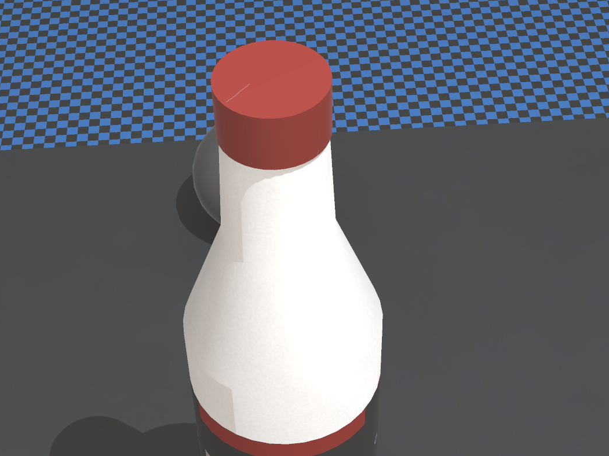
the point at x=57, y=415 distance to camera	52 centimeters
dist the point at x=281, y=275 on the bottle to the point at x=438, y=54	154.5 centimeters
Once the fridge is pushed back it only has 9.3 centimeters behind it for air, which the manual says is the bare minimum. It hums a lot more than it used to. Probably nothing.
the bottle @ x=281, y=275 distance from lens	33.7 centimeters
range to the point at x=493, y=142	62.9 centimeters
